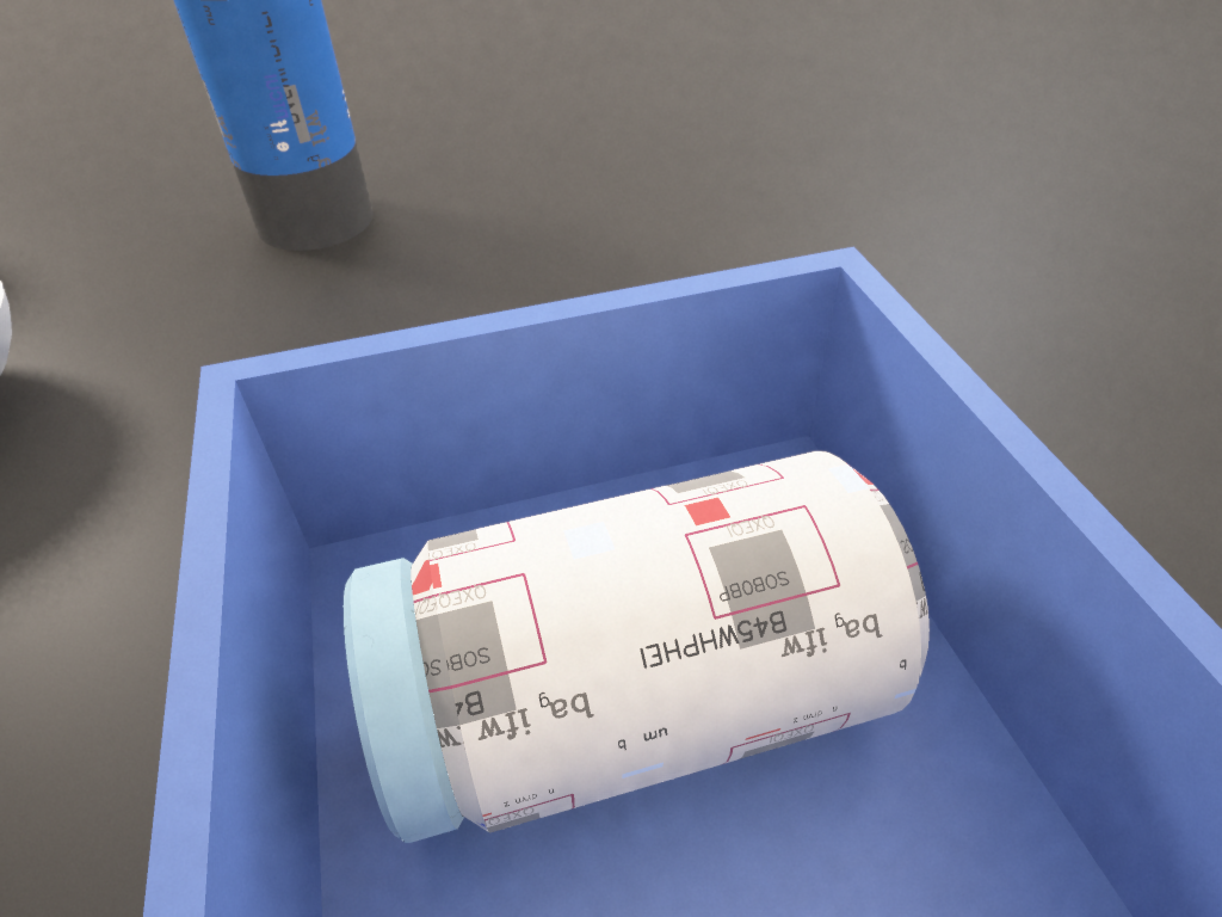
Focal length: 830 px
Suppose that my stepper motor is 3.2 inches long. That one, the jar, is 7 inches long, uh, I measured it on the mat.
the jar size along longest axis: 7 inches.
